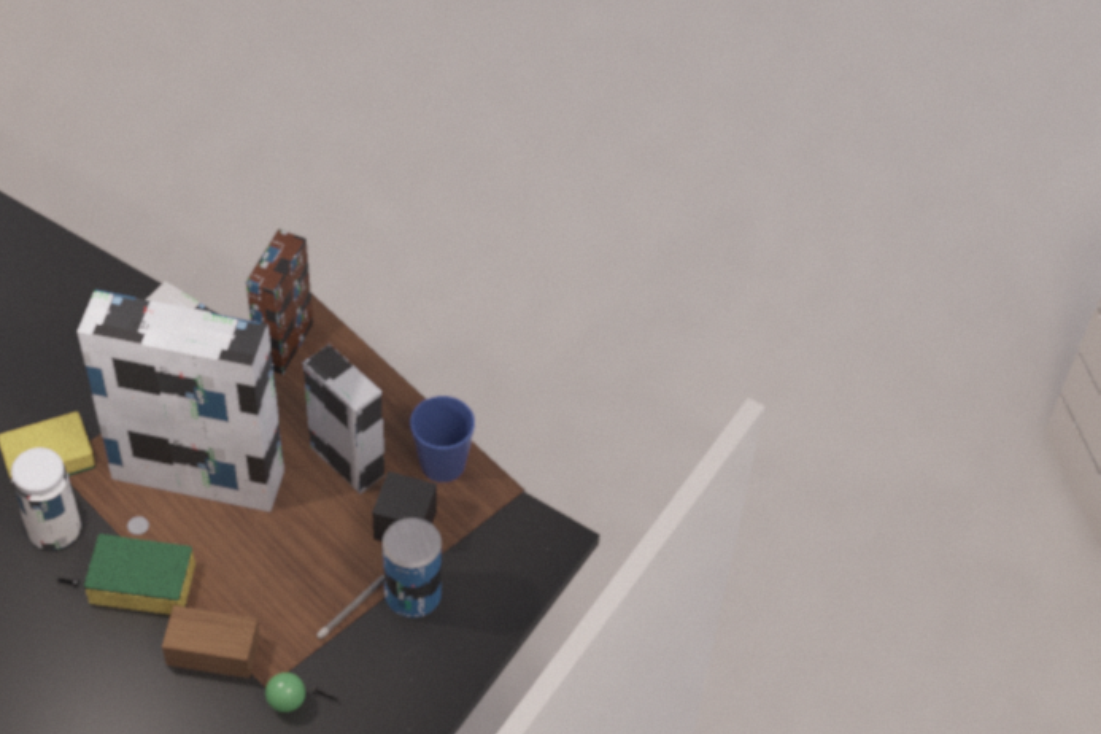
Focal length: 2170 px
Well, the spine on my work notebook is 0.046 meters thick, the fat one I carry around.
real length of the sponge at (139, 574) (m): 0.12
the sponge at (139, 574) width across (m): 0.08
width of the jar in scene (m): 0.06
